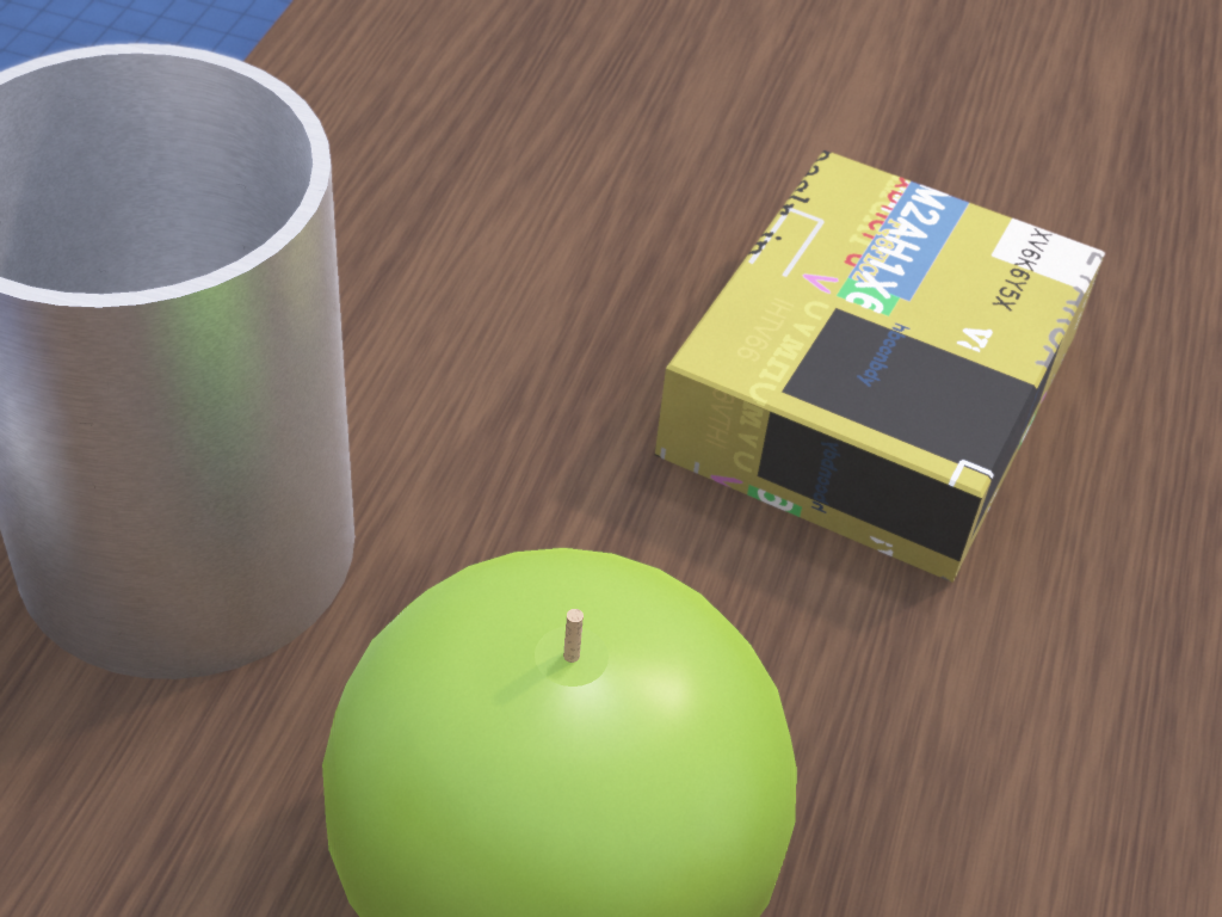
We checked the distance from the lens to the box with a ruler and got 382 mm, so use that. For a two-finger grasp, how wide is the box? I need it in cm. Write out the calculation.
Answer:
Depth = 38.2 cm (your figure)
Endpoints: (725, 288), (1032, 419)
Span in pixels = sqrt((1032 - 725)**2 + (419 - 288)**2) = 334 px
Focal length ~ 1740 px
Actual span = depth * span in pixels / focal length = 38.2 * 334 / 1740 = 7.3 cm
